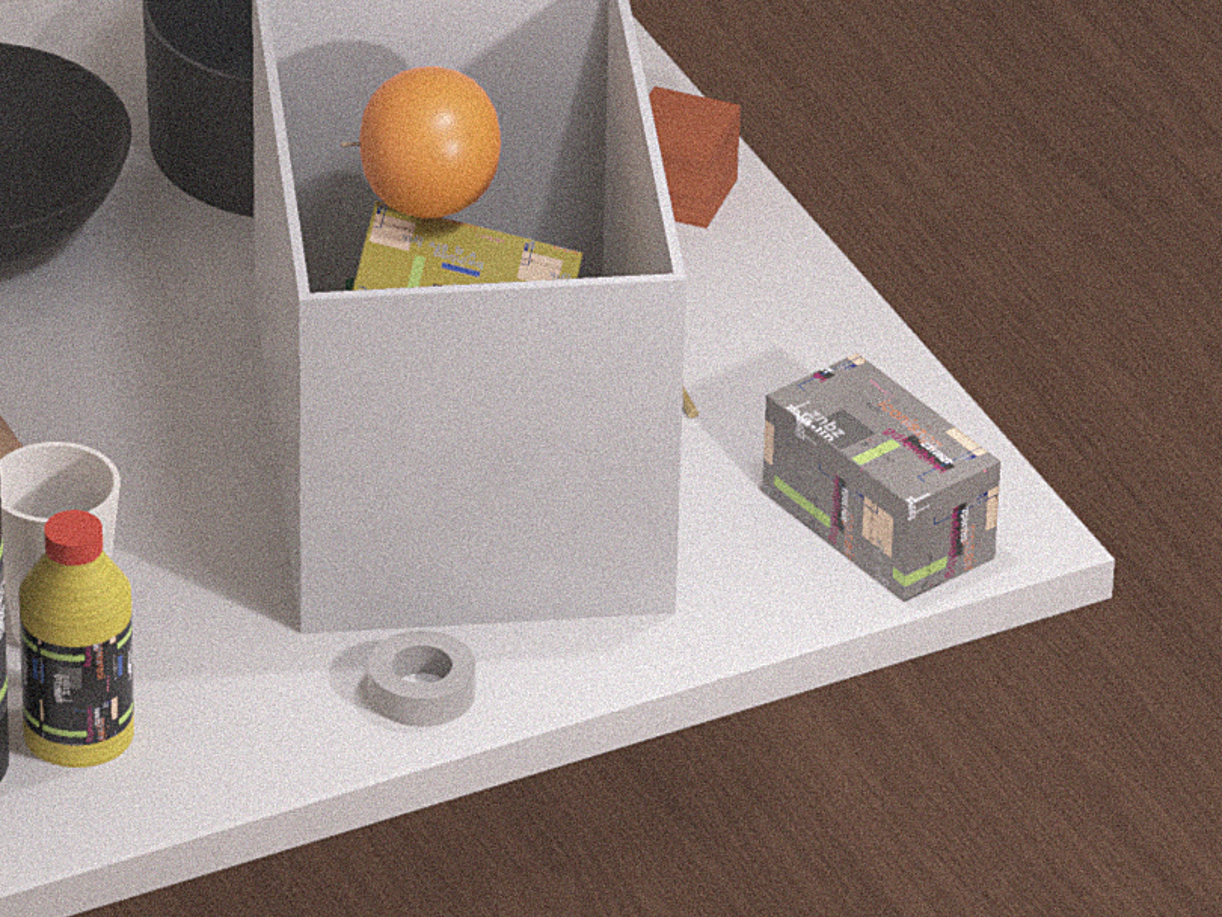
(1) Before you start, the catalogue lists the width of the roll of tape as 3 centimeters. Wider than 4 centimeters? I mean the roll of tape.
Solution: No.
